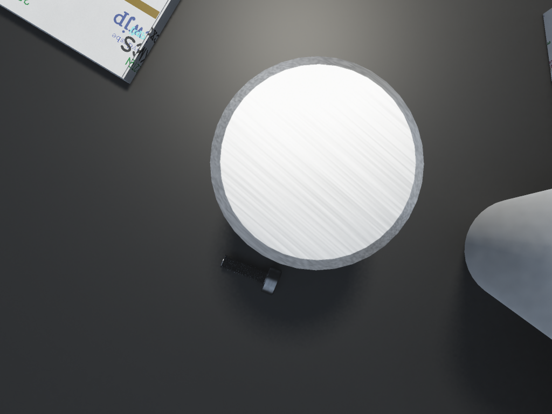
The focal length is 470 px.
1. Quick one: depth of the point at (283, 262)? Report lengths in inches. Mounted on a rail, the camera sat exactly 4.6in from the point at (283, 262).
4.6in
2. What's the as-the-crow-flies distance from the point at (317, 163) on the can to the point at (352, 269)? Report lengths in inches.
about 3.6in
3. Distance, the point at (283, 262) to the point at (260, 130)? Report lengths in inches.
about 1.3in
